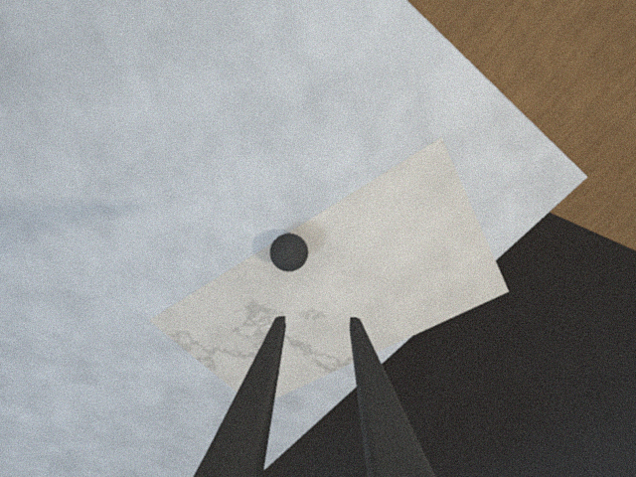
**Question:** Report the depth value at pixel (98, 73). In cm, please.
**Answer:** about 25.6 centimetres

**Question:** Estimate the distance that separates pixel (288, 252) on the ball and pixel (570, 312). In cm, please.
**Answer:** about 54.1 centimetres

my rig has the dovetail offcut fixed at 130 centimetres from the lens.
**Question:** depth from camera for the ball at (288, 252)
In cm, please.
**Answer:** about 29.4 centimetres

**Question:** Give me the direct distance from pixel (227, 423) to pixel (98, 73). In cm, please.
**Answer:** about 33 centimetres

